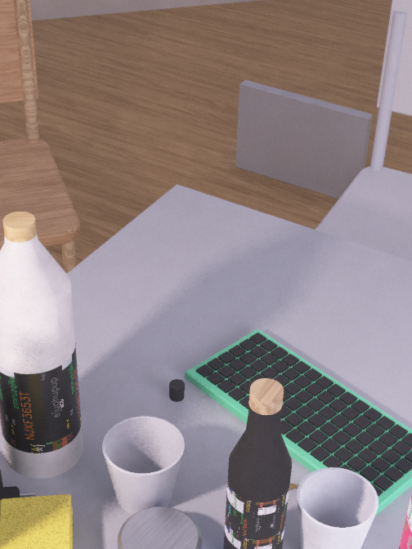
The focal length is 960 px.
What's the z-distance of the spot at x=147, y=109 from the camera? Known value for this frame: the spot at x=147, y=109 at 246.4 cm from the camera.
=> 246.4 cm.
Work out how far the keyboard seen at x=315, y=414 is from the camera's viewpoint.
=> 81.8 cm.
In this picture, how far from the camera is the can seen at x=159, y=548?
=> 68.3 cm.
